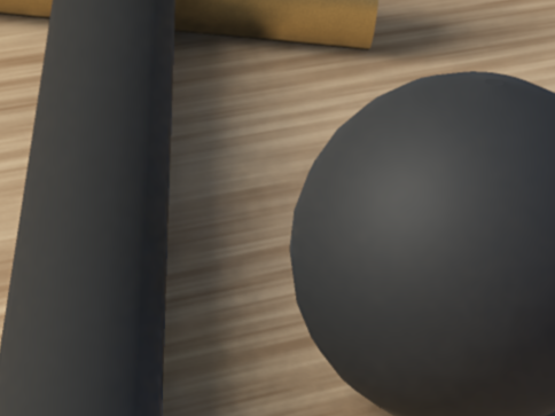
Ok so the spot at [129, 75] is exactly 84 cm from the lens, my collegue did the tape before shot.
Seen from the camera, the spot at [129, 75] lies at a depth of 84 cm.
